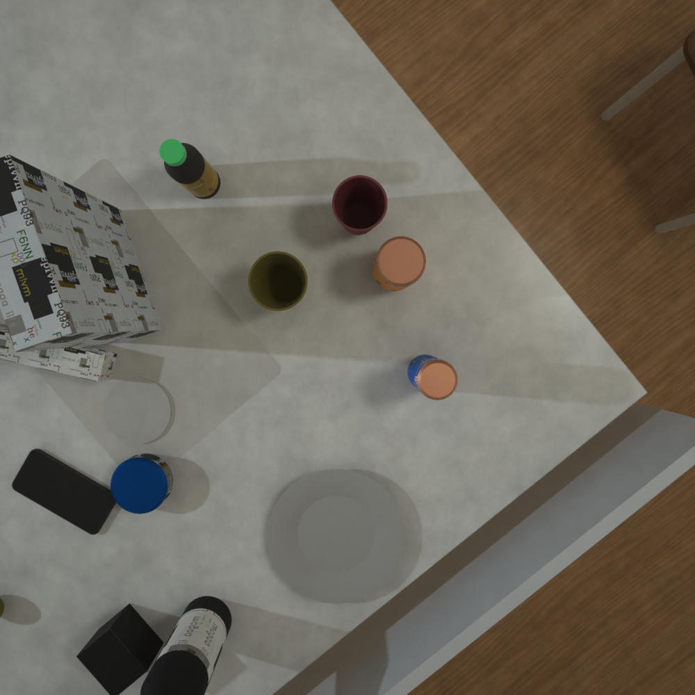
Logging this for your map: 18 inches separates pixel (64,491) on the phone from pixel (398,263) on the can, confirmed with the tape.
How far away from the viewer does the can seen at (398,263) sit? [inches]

22.4 inches

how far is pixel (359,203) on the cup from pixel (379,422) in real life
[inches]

9.8 inches

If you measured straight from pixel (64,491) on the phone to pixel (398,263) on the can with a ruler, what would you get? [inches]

18 inches

